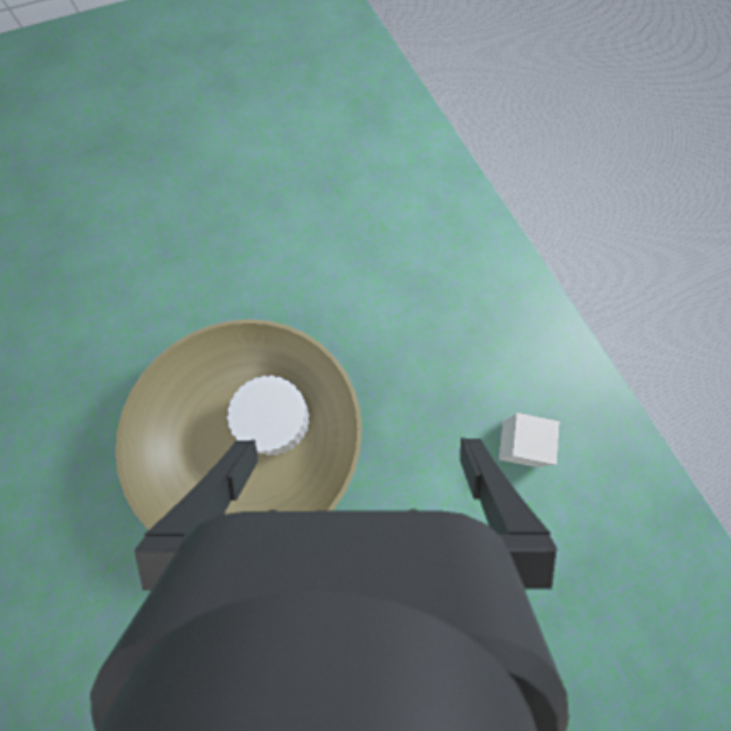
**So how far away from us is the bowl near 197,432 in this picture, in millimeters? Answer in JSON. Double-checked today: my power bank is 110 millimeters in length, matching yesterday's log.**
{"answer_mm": 330}

